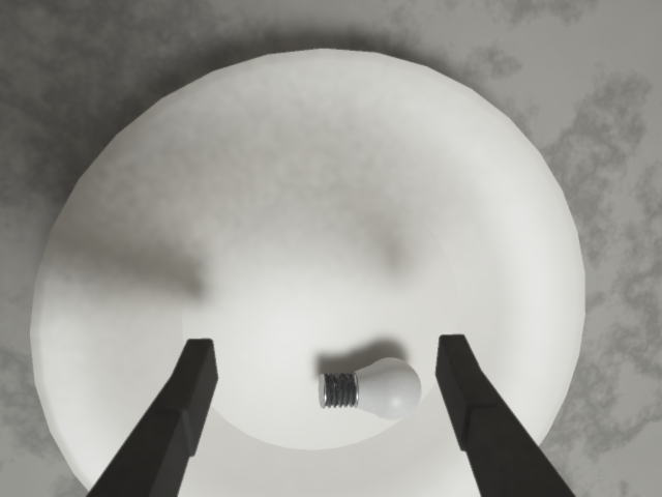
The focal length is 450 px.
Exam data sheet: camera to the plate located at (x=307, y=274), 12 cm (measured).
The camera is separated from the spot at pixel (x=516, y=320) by 13 cm.
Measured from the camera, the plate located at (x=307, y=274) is 12 cm away.
